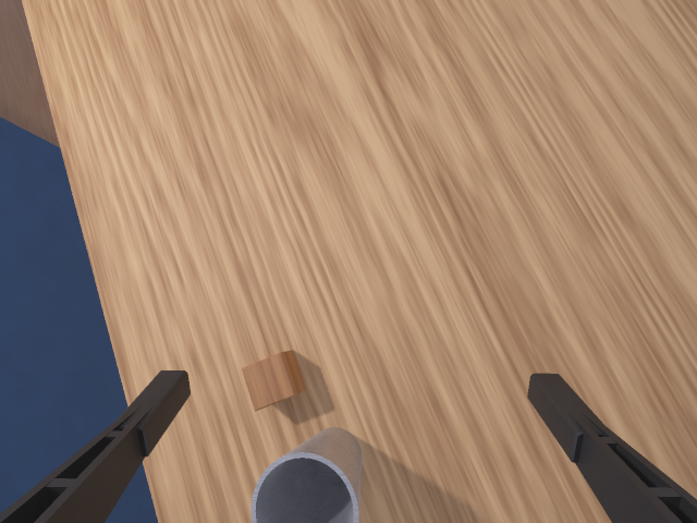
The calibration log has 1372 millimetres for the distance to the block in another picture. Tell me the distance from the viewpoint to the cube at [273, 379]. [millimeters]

303 millimetres or so.

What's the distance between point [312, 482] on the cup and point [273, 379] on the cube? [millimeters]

Somewhere around 87 millimetres.

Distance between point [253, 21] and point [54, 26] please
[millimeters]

I'd say 247 millimetres.

